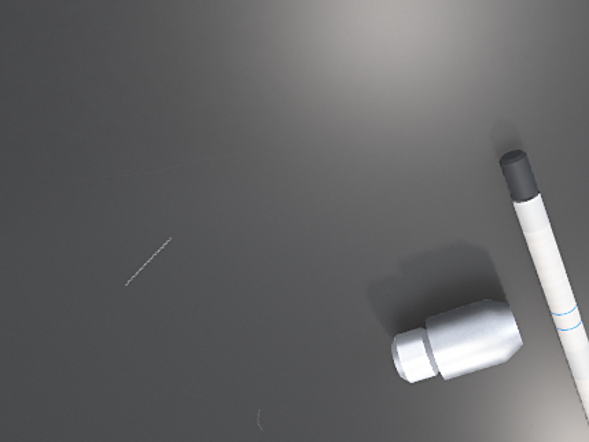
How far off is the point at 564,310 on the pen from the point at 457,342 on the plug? 4 cm or so.
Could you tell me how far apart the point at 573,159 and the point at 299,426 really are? Close to 14 cm.
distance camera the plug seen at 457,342 Looks like 23 cm.
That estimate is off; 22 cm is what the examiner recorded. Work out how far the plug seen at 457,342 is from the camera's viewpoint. That's 22 cm.
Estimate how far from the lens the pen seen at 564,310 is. The depth is 22 cm.
